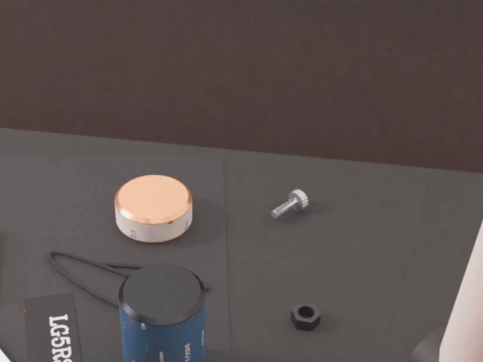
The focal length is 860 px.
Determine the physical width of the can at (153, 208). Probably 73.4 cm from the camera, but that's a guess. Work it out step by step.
Depth ≈ 93.5 cm
Opposite edges: (115, 209), (191, 209)
Apparent size = 191 − 115 = 76 px
Real size = depth × apparent size / focal length = 93.5 × 76 / 860 = 8.3 cm
